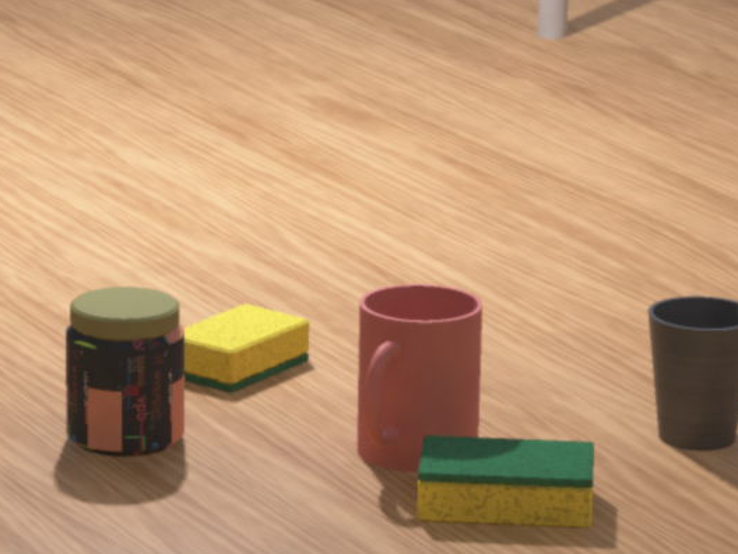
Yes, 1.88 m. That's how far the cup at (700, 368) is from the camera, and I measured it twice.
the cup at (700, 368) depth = 1.88 m
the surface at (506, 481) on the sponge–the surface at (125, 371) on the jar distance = 0.21 m
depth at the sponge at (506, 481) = 1.79 m
